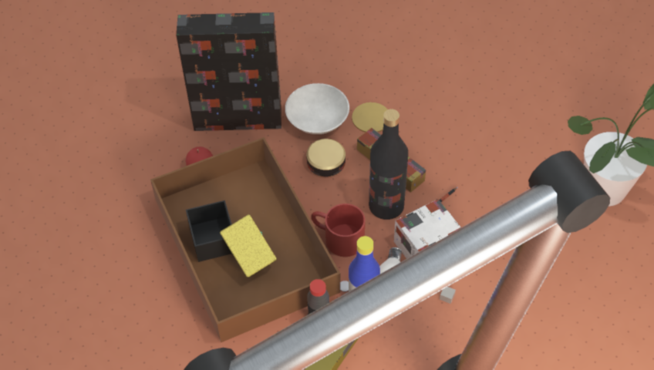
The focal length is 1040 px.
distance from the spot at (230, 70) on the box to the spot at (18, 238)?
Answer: Approximately 0.57 m.
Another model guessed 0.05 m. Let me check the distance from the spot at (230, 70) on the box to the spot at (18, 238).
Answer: Approximately 0.57 m.
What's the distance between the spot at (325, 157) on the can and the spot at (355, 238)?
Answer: Approximately 0.24 m.
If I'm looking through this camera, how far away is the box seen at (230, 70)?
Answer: Approximately 2.19 m.
